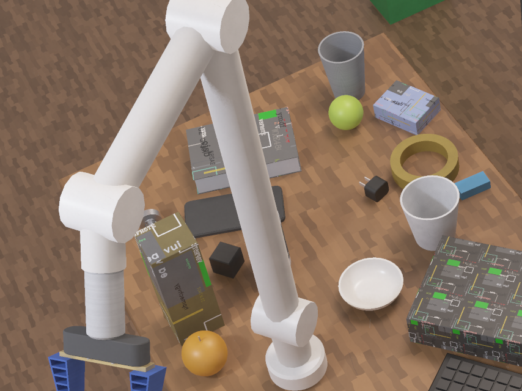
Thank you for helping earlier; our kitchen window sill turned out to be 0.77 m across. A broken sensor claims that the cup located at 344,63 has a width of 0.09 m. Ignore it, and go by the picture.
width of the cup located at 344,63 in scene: 0.07 m
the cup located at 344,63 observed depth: 2.5 m
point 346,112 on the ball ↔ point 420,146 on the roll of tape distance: 0.13 m
